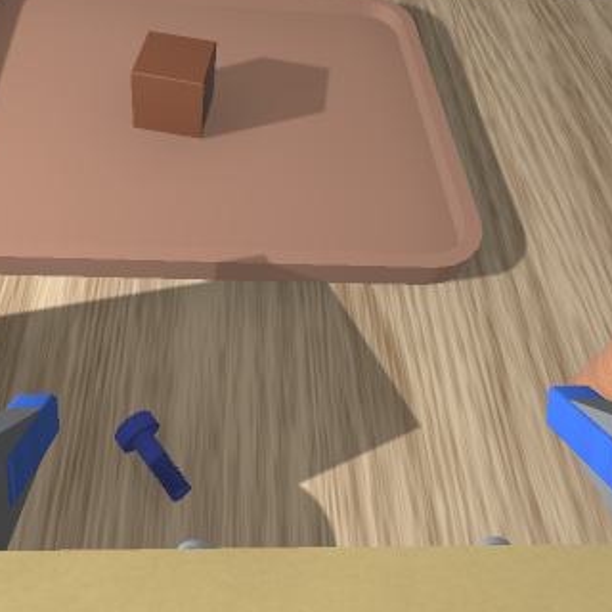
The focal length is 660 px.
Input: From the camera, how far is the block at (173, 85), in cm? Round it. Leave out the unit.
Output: 30
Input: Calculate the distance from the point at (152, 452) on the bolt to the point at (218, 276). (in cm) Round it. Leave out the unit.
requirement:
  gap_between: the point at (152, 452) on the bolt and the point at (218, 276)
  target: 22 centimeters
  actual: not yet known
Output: 8
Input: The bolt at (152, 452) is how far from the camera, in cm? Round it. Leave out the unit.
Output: 23
